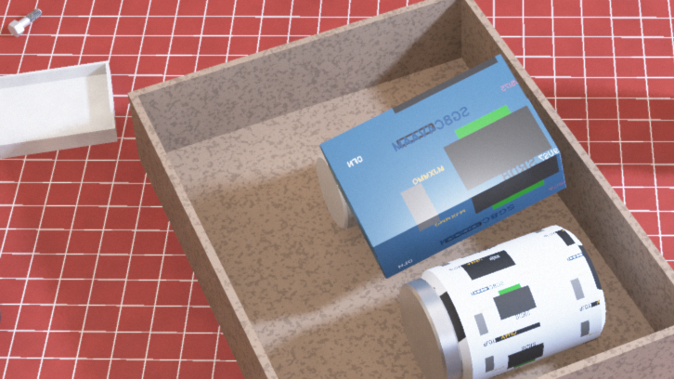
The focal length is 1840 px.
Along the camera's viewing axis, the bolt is 1.65 m out.
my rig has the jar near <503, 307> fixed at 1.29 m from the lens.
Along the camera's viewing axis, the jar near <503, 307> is 1.29 m out.
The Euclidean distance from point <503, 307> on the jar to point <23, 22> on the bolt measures 0.58 m.
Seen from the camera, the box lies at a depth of 1.33 m.
